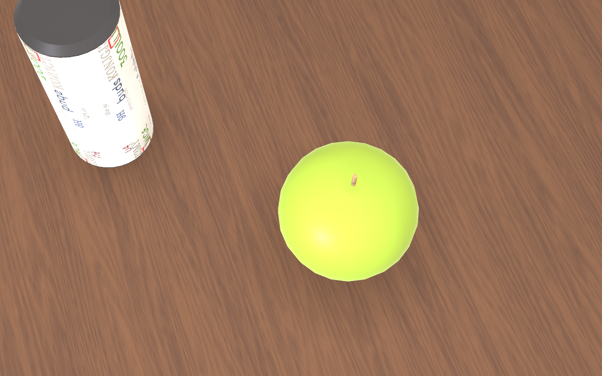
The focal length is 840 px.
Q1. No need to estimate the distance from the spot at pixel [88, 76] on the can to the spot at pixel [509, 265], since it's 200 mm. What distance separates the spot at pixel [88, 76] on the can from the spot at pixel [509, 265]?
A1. I get 200 mm.

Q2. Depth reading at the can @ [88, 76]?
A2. The camera is 319 mm from the can @ [88, 76].

